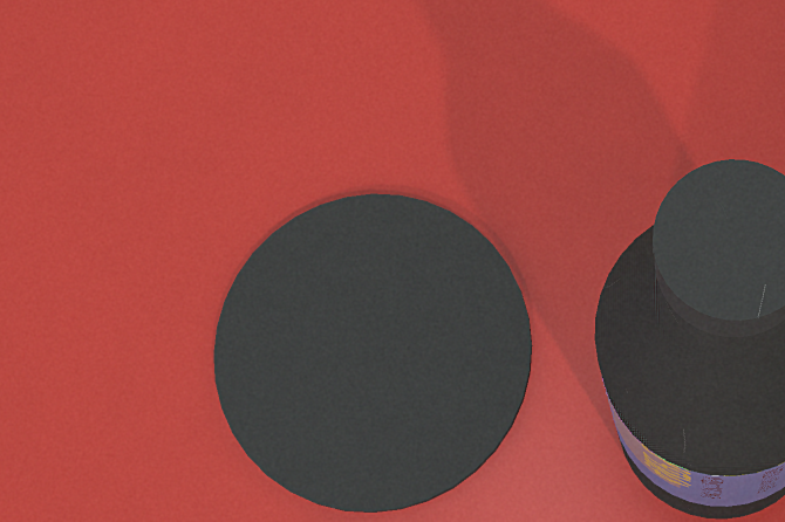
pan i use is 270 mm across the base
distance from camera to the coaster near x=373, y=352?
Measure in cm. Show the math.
Physical span ≈ 9.6 cm
Endpoints: (229, 425), (516, 282)
Span in pixels = √((516 − 229)² + (425 − 282)²) = 321 px
Focal length ≈ 1920 px
Depth = focal length × physical span ÷ span in pixels = 1920 × 9.6 ÷ 321 = 57.4 cm
